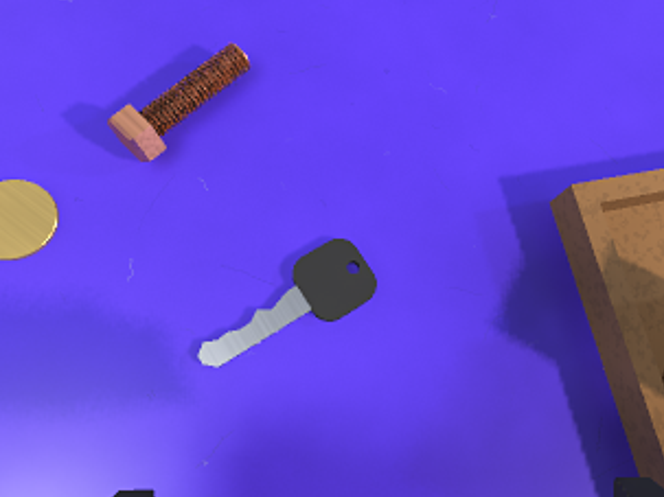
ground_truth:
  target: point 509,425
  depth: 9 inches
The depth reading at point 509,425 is 9 inches.
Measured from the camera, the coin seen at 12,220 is 9 inches away.
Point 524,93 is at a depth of 11 inches.
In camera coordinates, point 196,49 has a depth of 10 inches.
